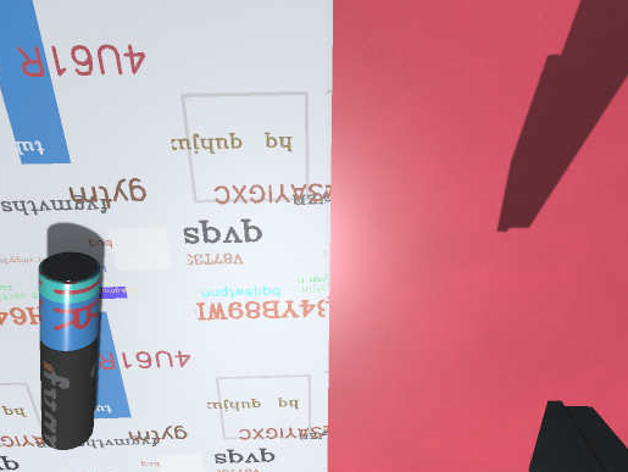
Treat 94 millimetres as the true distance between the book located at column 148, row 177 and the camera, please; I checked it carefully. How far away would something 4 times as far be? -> That would be 376 millimetres.
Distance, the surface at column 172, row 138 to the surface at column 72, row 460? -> From the surface at column 172, row 138 to the surface at column 72, row 460 it is 88 millimetres.
